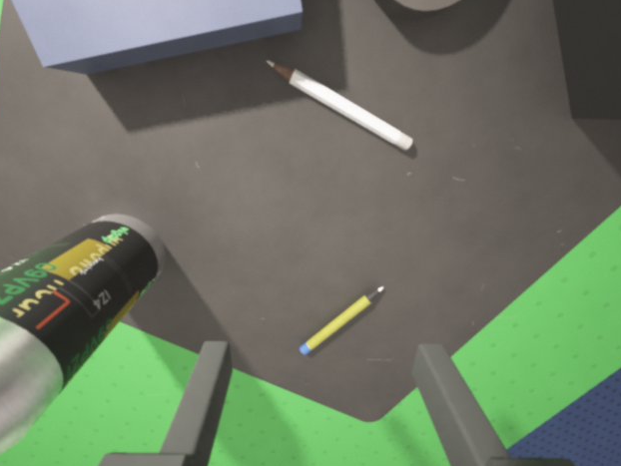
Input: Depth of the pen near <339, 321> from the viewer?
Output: roughly 25.3 cm
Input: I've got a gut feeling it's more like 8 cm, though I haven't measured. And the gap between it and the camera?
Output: roughly 25.3 cm
